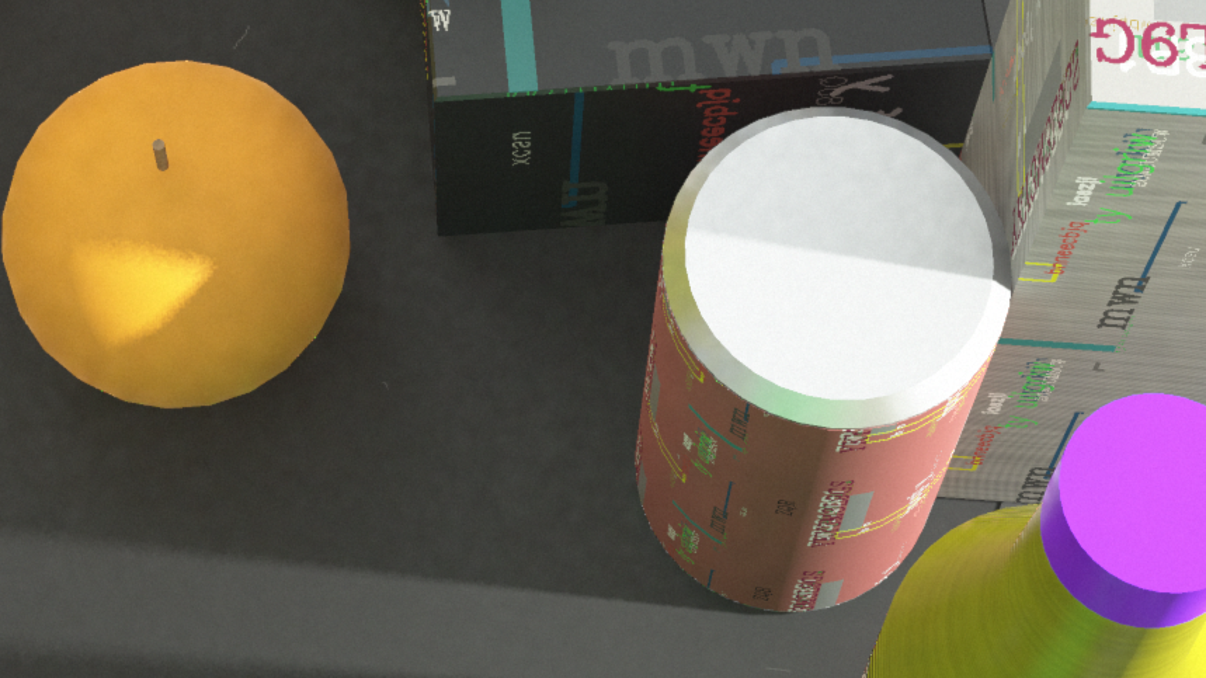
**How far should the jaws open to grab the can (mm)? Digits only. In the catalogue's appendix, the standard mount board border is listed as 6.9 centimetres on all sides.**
66

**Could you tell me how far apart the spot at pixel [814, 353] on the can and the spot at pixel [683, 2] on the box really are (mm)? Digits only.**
114

